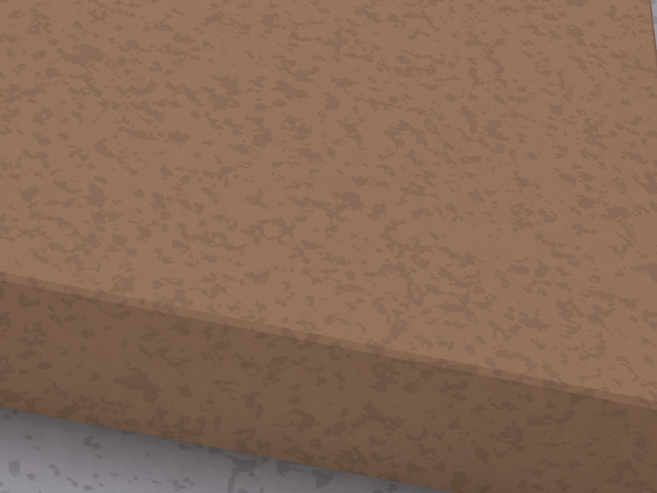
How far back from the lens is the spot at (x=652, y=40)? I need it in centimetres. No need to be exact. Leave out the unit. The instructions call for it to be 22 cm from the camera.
35

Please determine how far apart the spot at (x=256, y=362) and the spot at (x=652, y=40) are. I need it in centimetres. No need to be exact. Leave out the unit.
11

